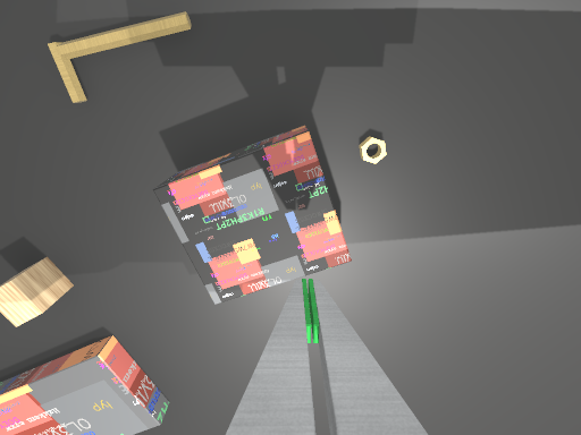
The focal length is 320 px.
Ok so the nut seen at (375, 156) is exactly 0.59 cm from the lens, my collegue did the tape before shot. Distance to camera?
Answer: It looks closer to 22.3 cm, so I'd double-check that 0.59 cm.
